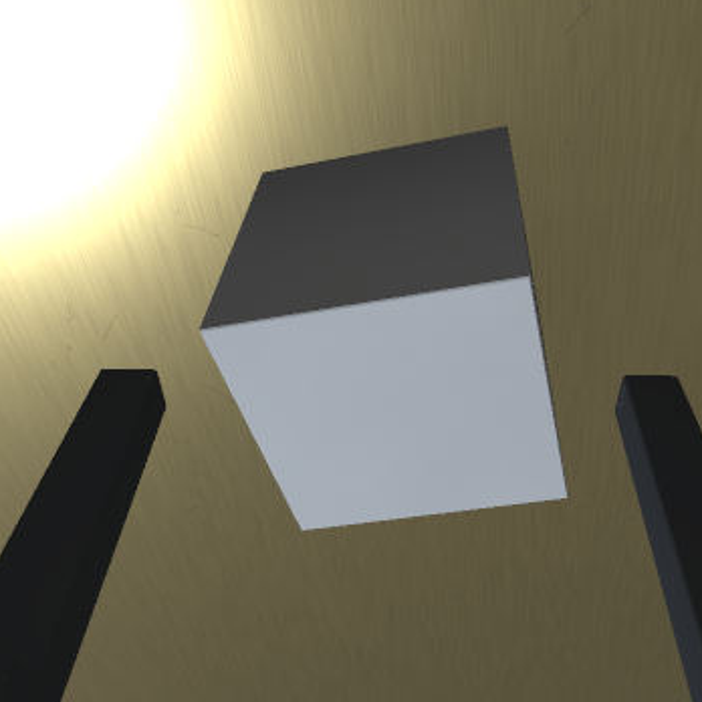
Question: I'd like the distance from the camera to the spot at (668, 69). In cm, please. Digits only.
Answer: 15.4

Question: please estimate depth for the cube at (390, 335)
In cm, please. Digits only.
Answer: 13.5

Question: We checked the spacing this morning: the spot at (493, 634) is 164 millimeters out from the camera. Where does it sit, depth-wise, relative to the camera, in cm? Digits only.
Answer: 16.4

